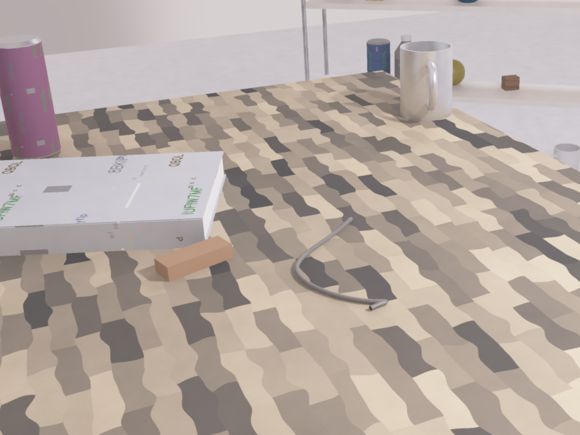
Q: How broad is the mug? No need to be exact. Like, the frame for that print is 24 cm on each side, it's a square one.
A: 6 cm
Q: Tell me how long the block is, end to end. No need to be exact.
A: 6 cm
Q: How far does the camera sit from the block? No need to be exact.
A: 64 cm
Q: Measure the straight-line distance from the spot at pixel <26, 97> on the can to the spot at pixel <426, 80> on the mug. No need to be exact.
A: 46 cm
